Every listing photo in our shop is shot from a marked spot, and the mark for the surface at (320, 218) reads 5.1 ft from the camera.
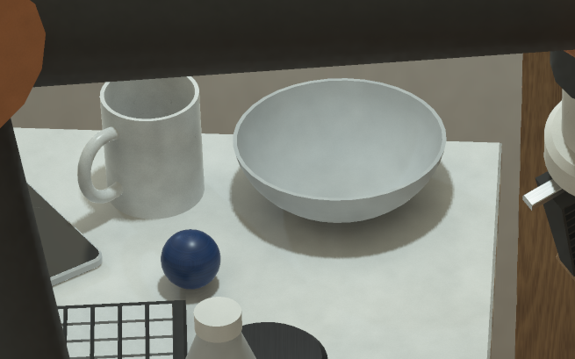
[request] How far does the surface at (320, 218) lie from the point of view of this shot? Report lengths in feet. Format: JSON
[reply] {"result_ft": 5.1}
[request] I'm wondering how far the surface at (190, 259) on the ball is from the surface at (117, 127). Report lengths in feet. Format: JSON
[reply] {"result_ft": 0.3}
